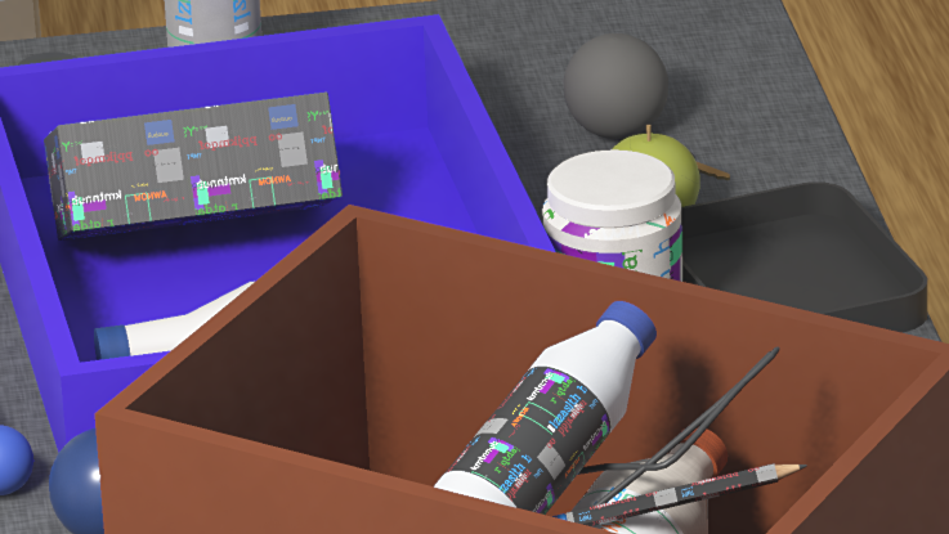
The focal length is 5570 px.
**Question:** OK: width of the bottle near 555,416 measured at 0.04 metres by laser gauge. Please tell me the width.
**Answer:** 0.04 metres

